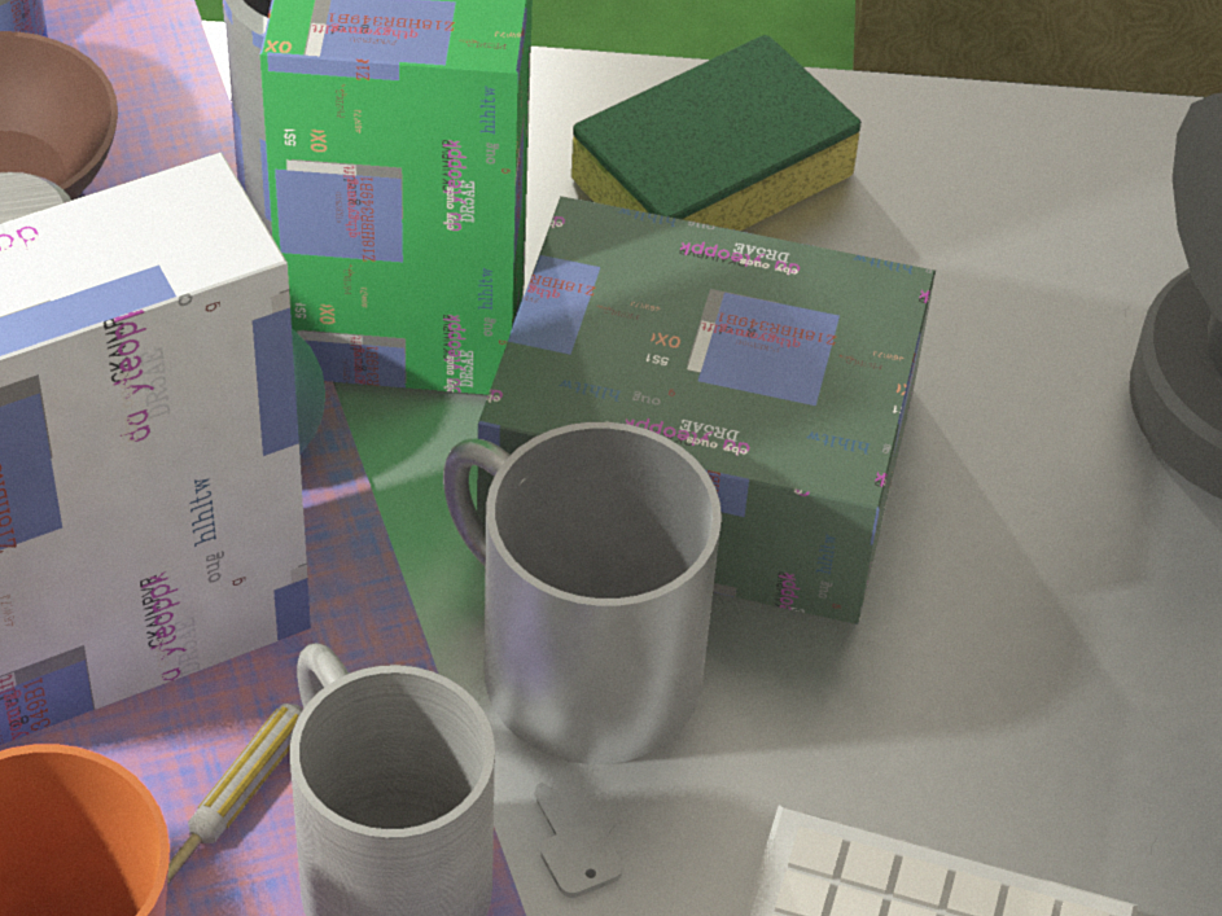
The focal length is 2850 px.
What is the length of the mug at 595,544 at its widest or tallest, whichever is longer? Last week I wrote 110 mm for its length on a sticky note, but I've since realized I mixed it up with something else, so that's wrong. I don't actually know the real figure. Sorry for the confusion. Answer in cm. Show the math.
Depth ≈ 104.7 cm
Endpoints: (571, 425), (620, 761)
Size in the image = √((620 - 571)² + (761 - 425)²) = 340 px
Real size = depth × size in the image / focal length = 104.7 × 340 / 2850 = 12.5 cm
